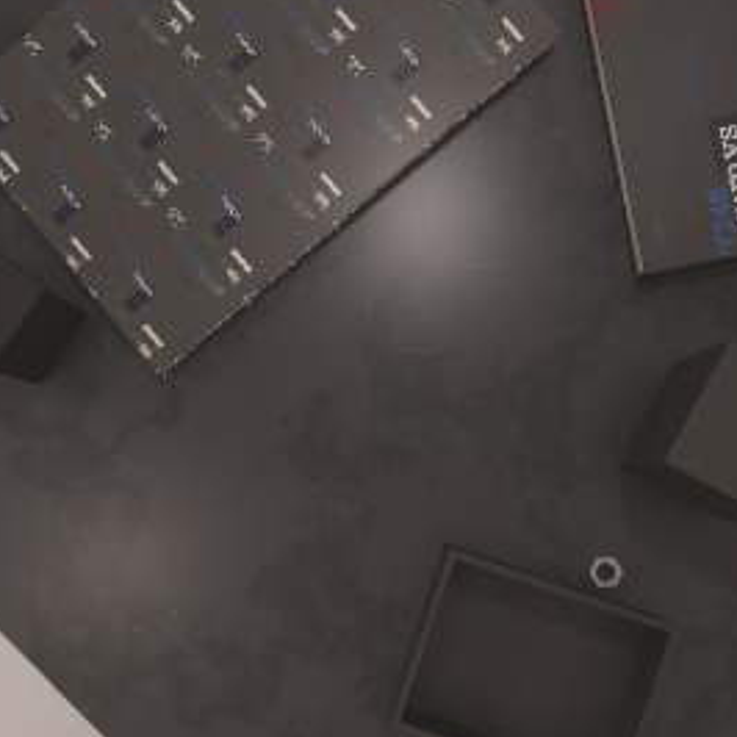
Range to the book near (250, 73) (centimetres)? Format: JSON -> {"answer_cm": 32.7}
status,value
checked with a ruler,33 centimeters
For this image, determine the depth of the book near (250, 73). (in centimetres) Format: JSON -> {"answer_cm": 33}
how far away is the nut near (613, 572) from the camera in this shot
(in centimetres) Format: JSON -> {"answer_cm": 29}
